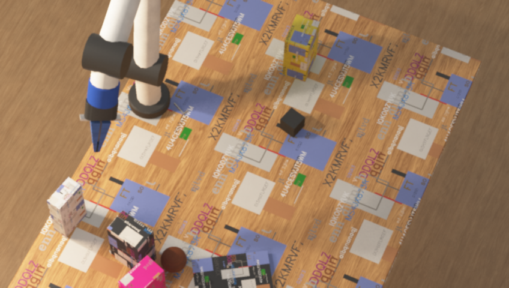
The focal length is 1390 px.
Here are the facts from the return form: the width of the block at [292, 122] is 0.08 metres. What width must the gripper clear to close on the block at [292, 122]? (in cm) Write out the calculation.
Actual span = 8.0 cm (given)
There's nothing to calculate: the width is 8.0 cm.
